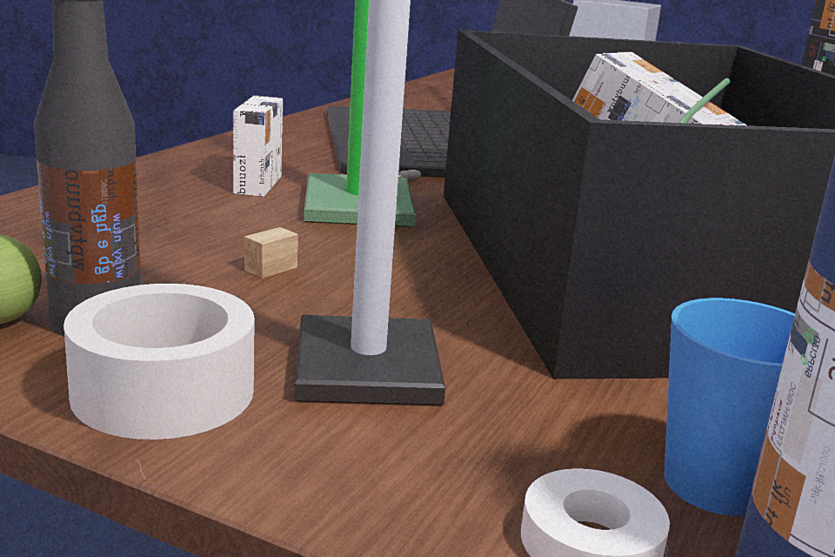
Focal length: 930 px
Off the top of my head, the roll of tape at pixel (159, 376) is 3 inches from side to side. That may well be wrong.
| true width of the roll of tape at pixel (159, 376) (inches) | 4 |
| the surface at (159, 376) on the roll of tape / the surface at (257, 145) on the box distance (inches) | 17.7 |
